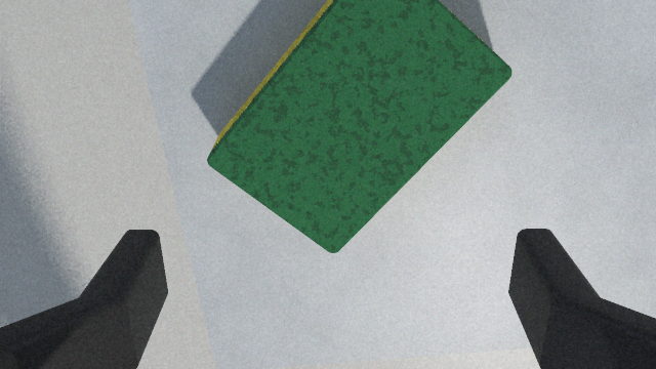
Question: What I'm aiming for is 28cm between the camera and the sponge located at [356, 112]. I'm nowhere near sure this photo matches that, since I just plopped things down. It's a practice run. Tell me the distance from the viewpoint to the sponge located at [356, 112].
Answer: Around 24cm

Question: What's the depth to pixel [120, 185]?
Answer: Around 29cm

